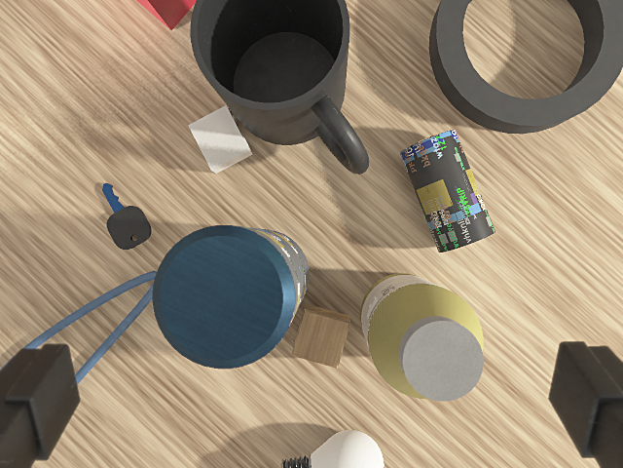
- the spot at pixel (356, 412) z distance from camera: 0.337 m
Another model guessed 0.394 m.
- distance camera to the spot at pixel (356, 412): 0.337 m
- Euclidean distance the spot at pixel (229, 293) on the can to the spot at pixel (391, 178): 0.162 m
